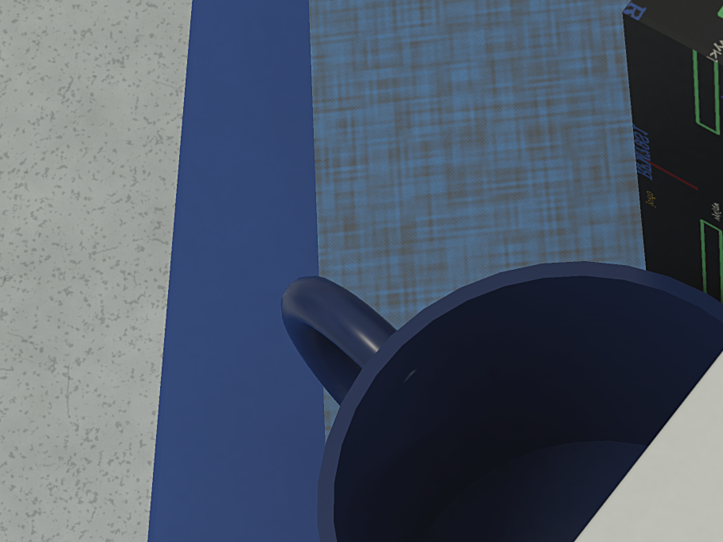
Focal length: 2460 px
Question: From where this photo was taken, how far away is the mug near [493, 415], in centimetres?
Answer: 50.8 centimeters

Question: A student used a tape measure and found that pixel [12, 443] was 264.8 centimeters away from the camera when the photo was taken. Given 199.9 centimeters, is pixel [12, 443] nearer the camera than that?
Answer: nope

